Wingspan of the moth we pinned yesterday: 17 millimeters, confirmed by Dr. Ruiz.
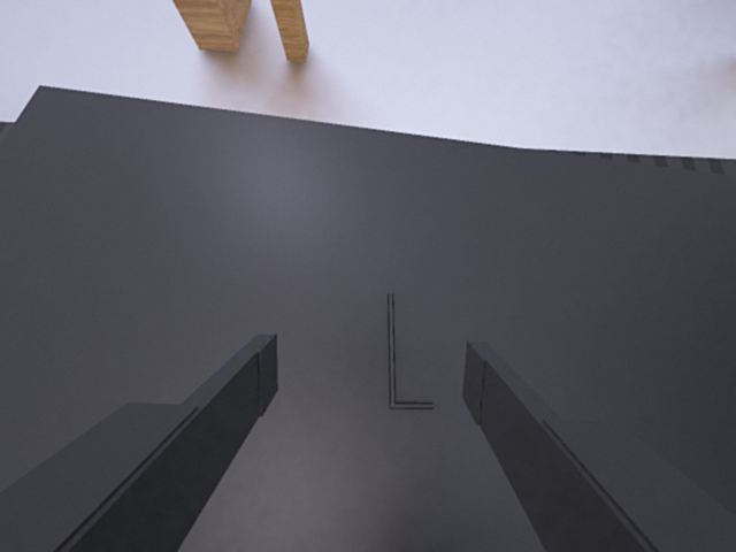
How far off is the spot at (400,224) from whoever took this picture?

~234 millimeters

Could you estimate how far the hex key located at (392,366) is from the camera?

~199 millimeters

